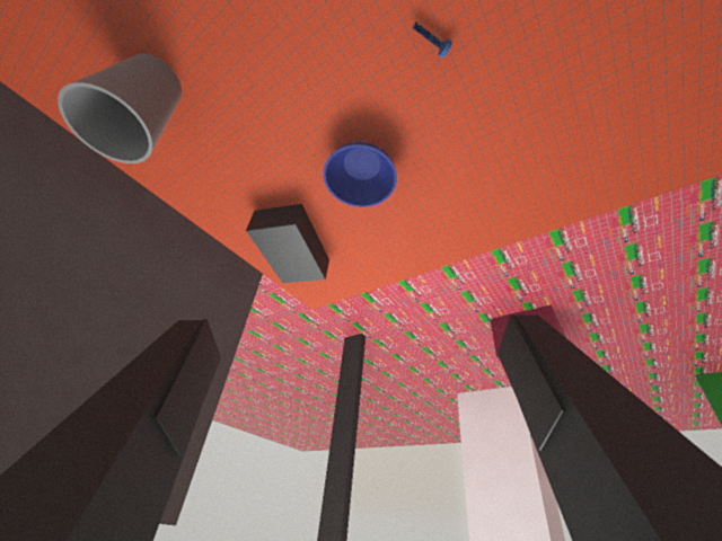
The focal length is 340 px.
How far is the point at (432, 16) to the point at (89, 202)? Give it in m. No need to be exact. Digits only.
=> 0.65
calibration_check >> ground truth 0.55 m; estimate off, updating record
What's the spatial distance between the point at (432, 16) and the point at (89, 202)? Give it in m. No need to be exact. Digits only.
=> 0.55
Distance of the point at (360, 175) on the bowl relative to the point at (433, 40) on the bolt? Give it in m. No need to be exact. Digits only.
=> 0.13
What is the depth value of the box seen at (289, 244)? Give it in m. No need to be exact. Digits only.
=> 0.4
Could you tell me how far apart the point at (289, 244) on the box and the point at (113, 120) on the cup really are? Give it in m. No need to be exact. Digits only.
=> 0.19
